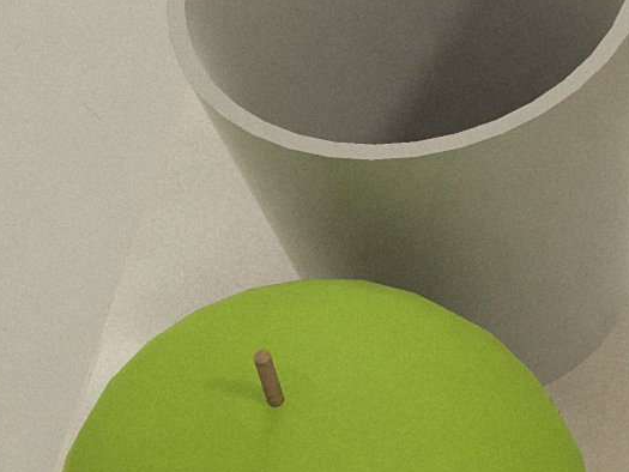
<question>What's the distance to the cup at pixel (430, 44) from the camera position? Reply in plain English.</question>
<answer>The depth of the cup at pixel (430, 44) is 21.5 inches.</answer>
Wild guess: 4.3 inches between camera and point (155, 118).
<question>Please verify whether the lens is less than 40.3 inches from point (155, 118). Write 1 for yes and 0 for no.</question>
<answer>0</answer>
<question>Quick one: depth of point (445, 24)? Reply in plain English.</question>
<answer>The distance from the camera to point (445, 24) is 21.4 inches.</answer>
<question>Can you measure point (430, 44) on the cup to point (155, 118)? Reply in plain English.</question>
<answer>The direct distance between point (430, 44) on the cup and point (155, 118) works out to 46.4 inches.</answer>
